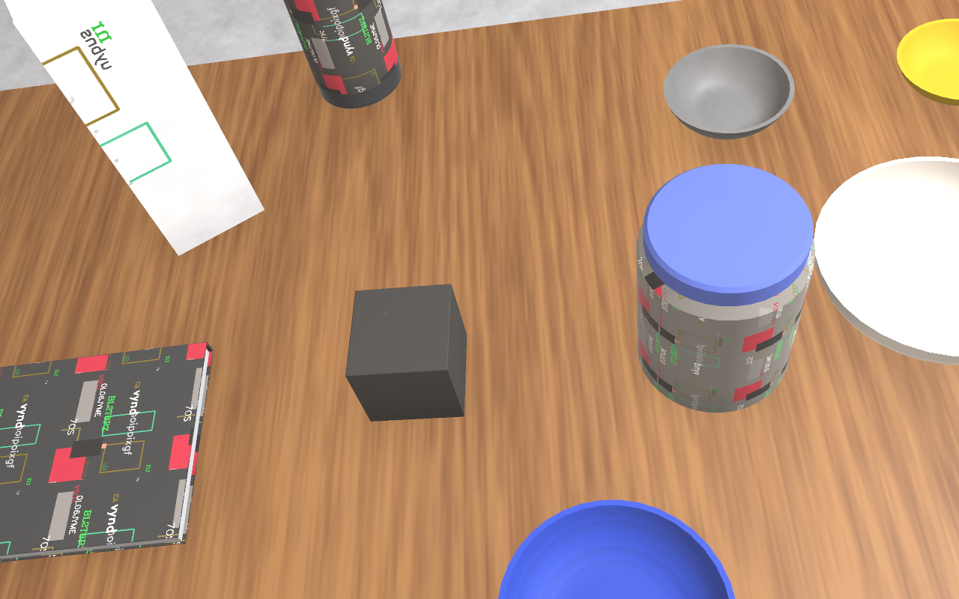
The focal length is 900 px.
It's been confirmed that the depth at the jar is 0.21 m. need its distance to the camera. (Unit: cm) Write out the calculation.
Depth = 21.0 cm (given)
So the depth is 21.0 cm.
